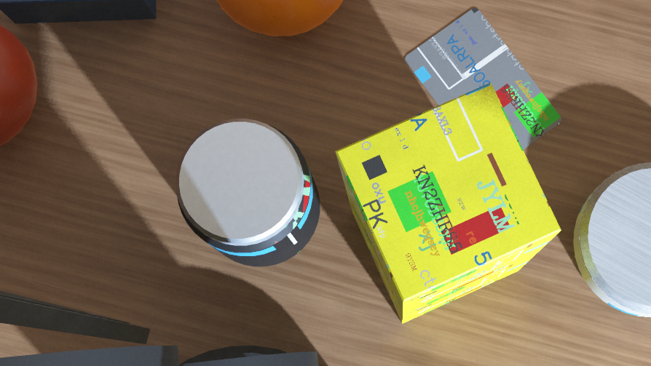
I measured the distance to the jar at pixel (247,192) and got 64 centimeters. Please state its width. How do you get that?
Distance from the camera ≈ 64.0 cm (your figure)
Endpoints: (202, 239), (296, 145)
Size in pixels = √((296 - 202)² + (239 - 145)²) = 133 px
Focal length ≈ 1290 px
Real size = distance from the camera × size in pixels / focal length = 64.0 × 133 / 1290 = 6.6 cm
